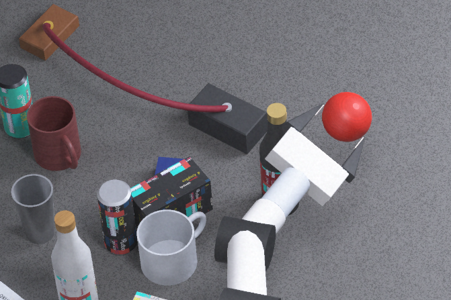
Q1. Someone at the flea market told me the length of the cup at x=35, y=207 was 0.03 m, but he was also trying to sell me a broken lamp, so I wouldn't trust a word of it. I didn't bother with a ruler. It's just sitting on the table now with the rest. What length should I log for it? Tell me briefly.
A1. 0.11 m or so.

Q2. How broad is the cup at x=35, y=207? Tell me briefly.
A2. Something like 0.06 m.

